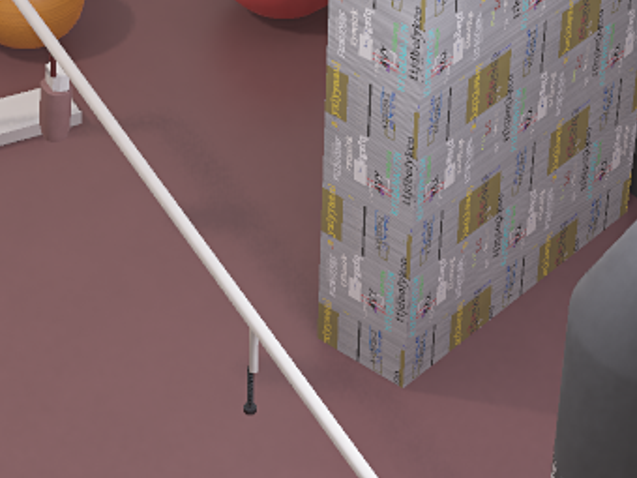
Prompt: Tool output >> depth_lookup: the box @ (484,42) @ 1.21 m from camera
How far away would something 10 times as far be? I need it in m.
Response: 12.1 m

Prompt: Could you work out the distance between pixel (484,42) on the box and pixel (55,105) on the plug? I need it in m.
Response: 0.18 m

